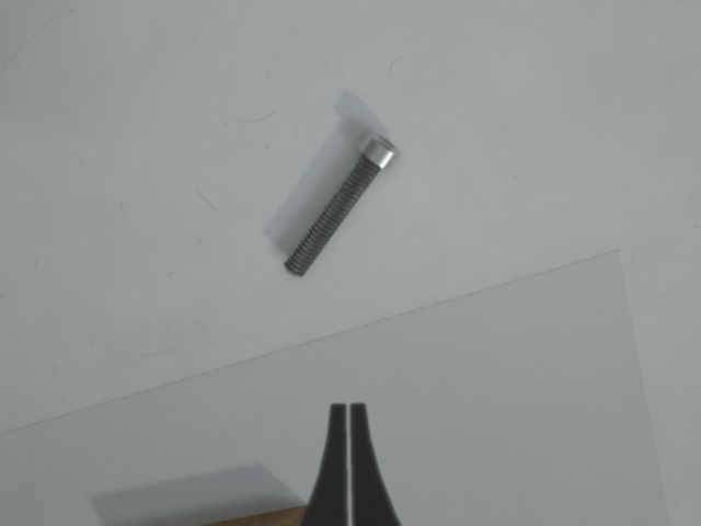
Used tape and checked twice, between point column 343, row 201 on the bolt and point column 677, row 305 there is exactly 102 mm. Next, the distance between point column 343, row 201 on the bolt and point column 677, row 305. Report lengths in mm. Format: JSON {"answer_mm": 102}
